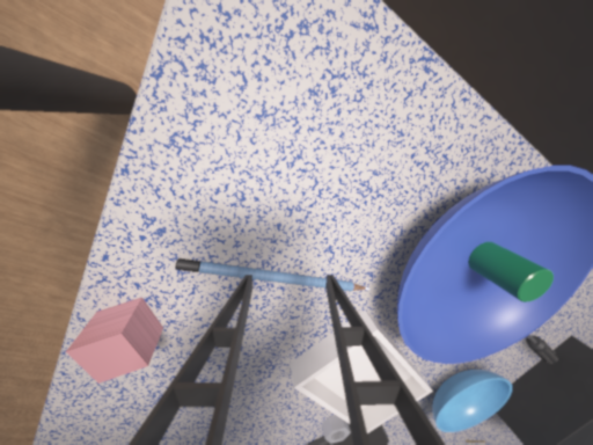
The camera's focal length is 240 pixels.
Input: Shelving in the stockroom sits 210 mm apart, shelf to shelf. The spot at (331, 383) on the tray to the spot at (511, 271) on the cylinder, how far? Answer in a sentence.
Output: Going straight from the spot at (331, 383) on the tray to the spot at (511, 271) on the cylinder covers 187 mm.
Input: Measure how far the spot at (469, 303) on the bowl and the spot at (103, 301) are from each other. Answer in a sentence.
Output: The spot at (469, 303) on the bowl and the spot at (103, 301) are 303 mm apart.
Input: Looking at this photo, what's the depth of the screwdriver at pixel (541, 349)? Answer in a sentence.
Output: The scene depth at the screwdriver at pixel (541, 349) is 270 mm.
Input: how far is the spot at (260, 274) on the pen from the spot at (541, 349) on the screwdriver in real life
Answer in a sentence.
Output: Measured point to point, the spot at (541, 349) on the screwdriver and the spot at (260, 274) on the pen are 342 mm apart.
